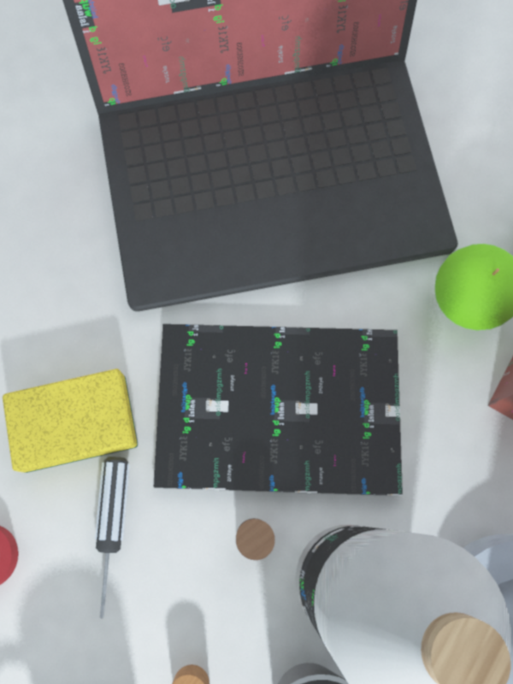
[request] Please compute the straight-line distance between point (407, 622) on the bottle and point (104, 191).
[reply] 48.1cm
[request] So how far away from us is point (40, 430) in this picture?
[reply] 56.6cm
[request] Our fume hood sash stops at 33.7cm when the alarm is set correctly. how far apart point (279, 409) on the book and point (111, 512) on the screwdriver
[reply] 16.1cm
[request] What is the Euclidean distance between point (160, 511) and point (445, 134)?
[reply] 43.8cm
